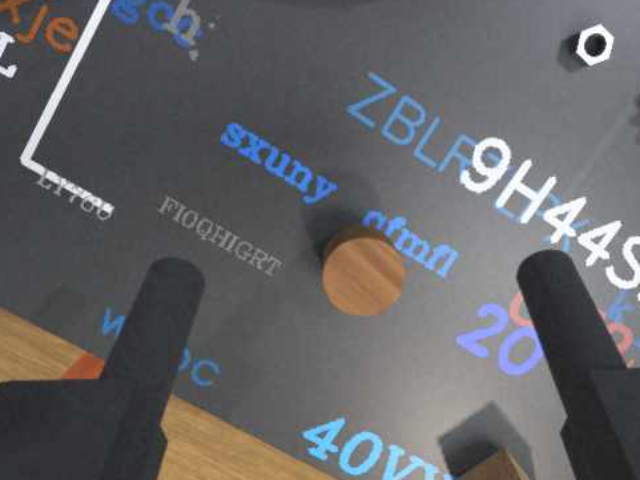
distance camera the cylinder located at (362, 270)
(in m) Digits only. 0.185
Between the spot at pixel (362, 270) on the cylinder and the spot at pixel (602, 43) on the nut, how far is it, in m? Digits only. 0.126
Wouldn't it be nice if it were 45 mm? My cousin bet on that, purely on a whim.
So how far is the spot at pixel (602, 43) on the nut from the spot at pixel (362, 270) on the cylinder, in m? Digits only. 0.126
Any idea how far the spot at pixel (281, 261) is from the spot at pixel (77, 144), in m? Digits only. 0.09
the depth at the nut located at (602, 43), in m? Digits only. 0.18
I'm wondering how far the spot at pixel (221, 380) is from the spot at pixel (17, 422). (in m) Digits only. 0.149
